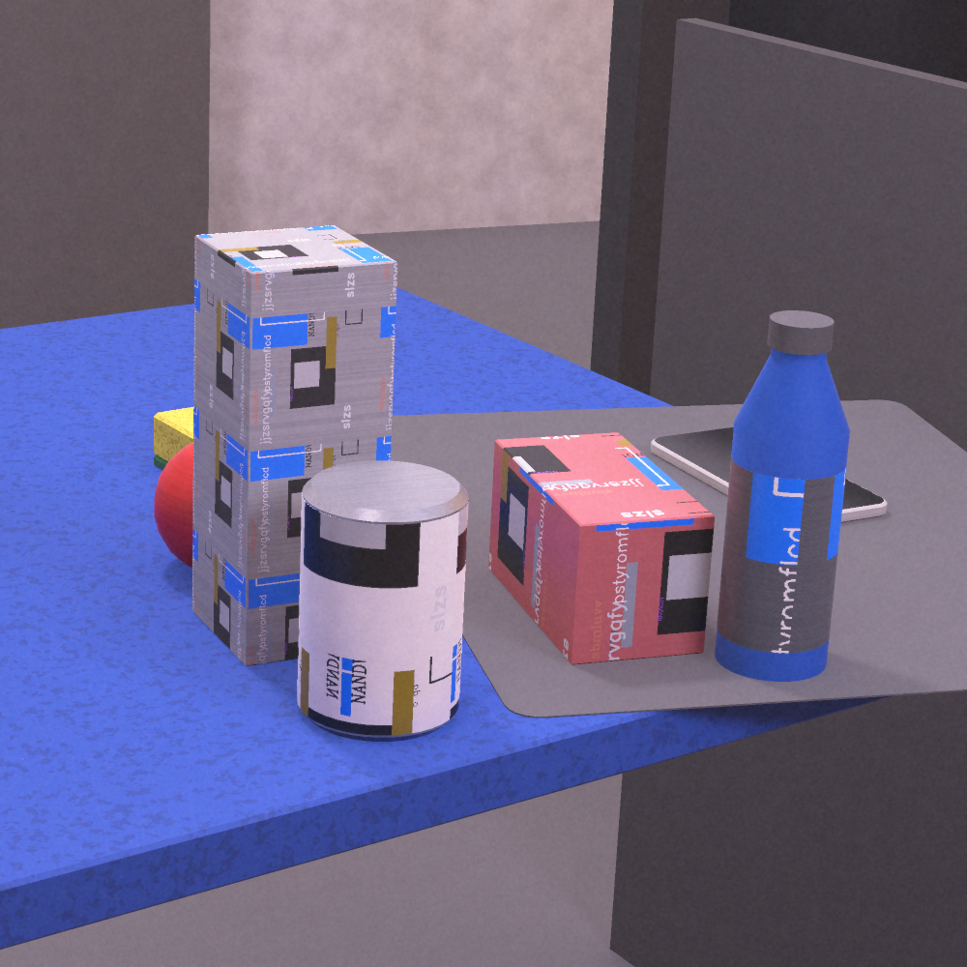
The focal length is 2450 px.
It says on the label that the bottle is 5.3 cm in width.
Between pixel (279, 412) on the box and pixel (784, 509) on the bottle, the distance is 23.7 cm.
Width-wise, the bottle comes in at 5.3 cm.
